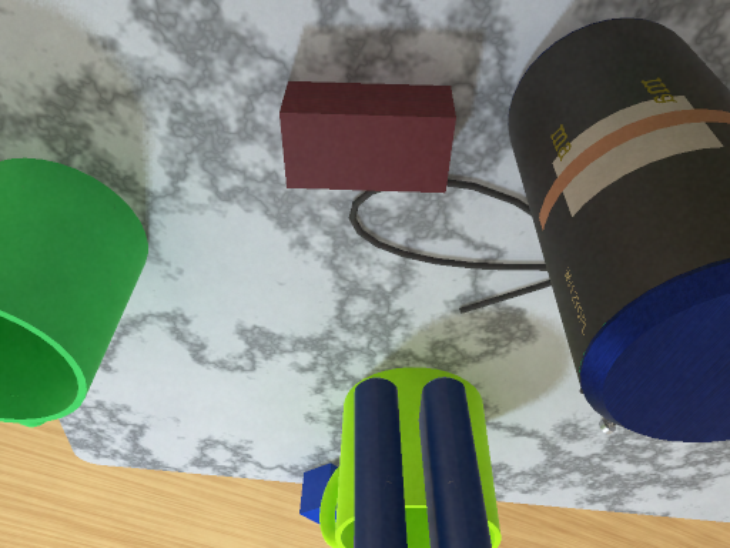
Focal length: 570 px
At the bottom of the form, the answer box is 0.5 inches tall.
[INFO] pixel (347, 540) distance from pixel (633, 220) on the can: 10.1 inches
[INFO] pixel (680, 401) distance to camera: 5.2 inches
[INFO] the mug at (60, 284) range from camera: 8.1 inches
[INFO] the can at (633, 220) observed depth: 5 inches
